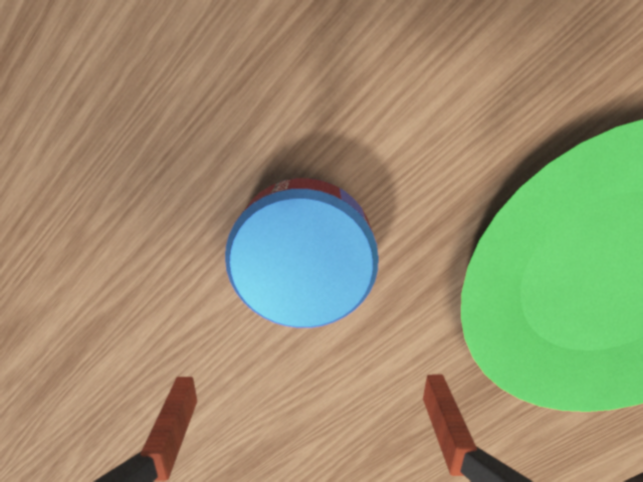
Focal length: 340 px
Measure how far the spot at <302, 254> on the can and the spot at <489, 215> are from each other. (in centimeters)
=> My estimate is 11.9 cm.
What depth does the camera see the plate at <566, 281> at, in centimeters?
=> Estimated at 22.4 cm.
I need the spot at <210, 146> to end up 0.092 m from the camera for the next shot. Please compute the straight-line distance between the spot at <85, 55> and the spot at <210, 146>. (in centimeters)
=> 7.5 cm
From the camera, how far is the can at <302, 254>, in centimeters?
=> It's roughly 18.4 cm from the lens.
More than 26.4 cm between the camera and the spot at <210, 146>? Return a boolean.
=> False
